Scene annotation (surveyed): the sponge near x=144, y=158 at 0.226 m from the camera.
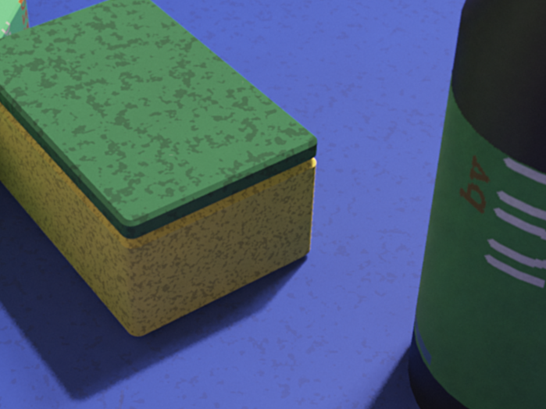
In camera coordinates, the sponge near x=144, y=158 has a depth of 0.226 m.
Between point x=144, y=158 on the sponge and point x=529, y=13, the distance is 0.085 m.
